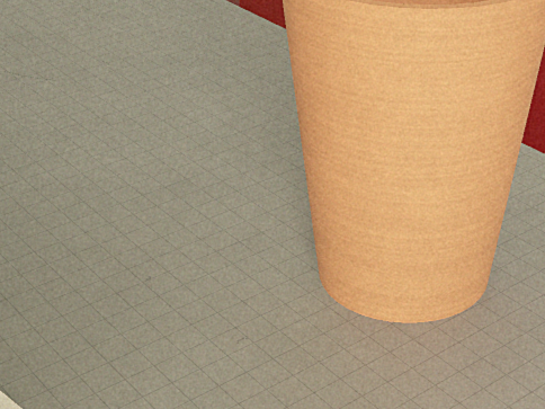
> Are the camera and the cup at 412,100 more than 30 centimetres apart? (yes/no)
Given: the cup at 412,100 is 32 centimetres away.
Yes.
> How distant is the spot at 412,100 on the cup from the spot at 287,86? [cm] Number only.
23
